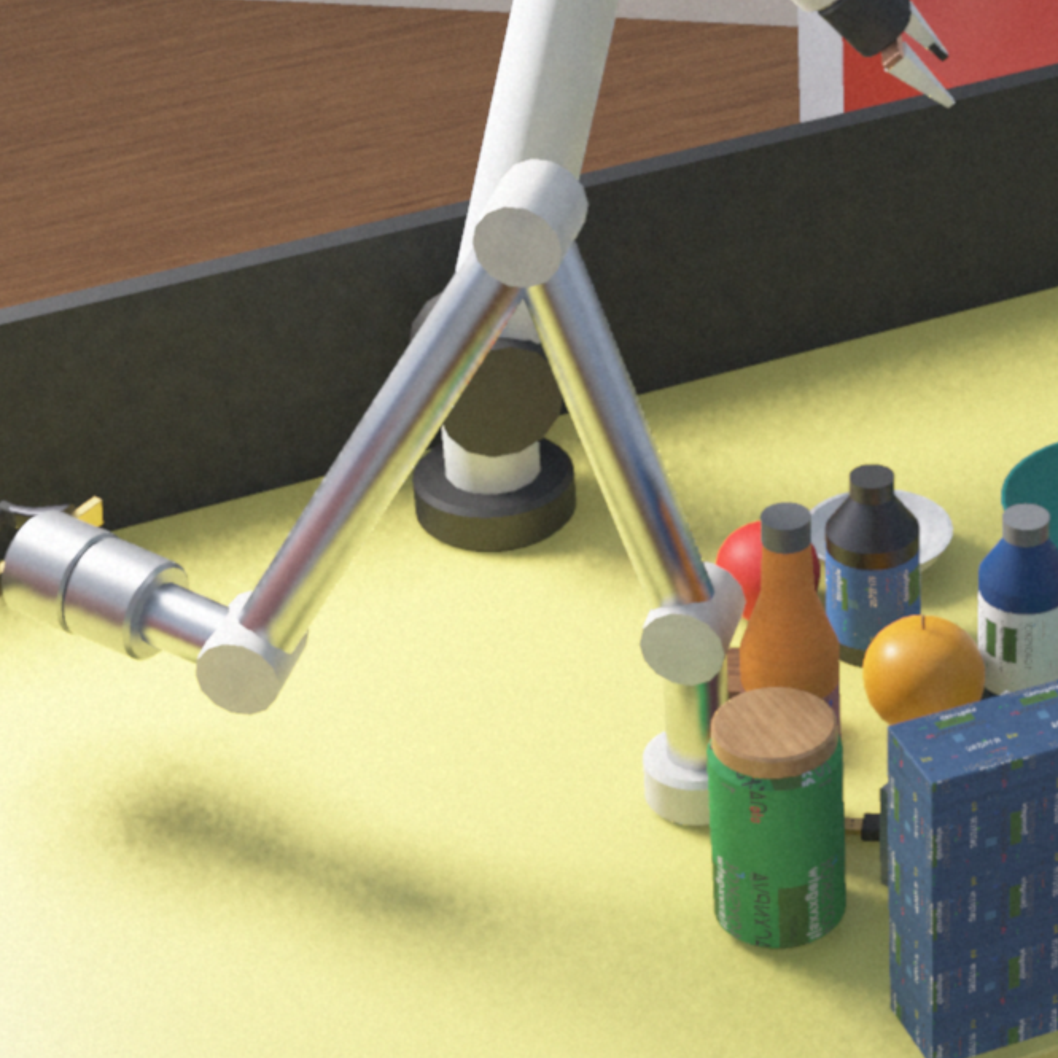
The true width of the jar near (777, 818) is 0.08 metres.
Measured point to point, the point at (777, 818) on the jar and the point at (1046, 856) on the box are 0.17 metres apart.
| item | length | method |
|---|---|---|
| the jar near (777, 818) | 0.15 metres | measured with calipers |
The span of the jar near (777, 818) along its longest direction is 0.15 metres.
